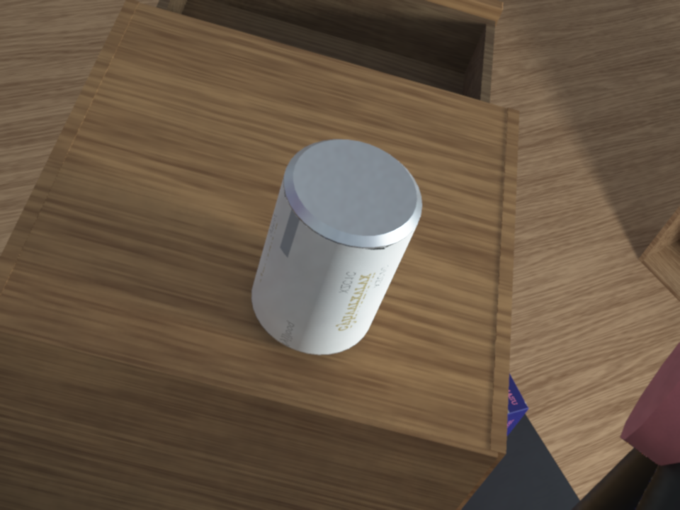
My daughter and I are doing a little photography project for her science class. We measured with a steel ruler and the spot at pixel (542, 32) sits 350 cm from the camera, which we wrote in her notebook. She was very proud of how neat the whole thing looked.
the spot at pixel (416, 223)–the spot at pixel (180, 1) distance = 51 cm
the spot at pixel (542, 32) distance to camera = 350 cm
